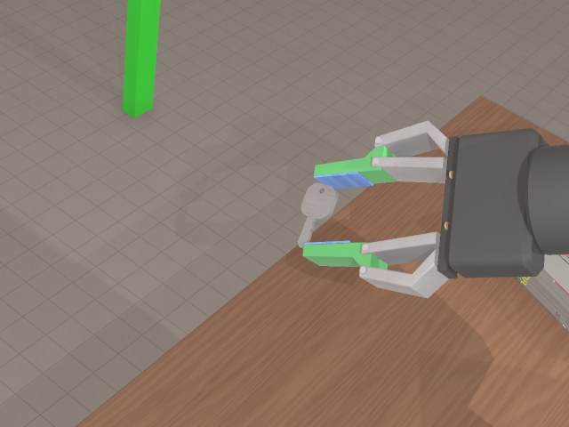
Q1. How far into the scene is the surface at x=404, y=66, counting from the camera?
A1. The distance from the camera to the surface at x=404, y=66 is 2353 millimetres.

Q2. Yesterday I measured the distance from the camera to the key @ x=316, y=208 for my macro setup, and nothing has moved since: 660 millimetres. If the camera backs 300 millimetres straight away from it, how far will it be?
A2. That comes to 960 millimetres.

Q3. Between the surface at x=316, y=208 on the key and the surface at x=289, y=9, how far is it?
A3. A straight line from the surface at x=316, y=208 on the key to the surface at x=289, y=9 would be 1869 millimetres long.

